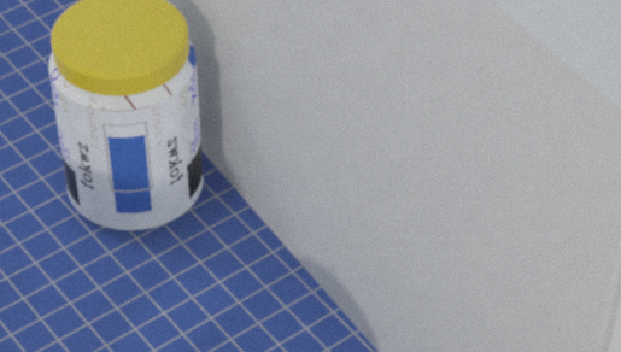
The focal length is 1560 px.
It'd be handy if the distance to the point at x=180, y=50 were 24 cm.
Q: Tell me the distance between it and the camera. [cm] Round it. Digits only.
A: 78
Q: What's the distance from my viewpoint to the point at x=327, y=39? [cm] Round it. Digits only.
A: 69
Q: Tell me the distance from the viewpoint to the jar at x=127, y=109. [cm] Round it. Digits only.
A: 77
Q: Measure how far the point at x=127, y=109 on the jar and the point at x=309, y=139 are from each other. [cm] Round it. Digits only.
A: 9
